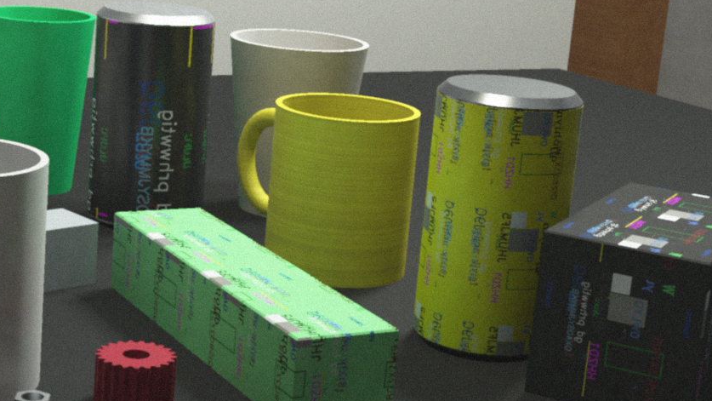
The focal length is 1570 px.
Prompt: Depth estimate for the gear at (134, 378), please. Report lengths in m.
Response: Somewhere near 0.608 m.

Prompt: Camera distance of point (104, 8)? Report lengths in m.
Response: 0.859 m.

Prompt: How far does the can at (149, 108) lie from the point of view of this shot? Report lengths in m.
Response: 0.85 m, roughly.

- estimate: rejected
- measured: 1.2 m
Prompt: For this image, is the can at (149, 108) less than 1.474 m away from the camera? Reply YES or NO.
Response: YES

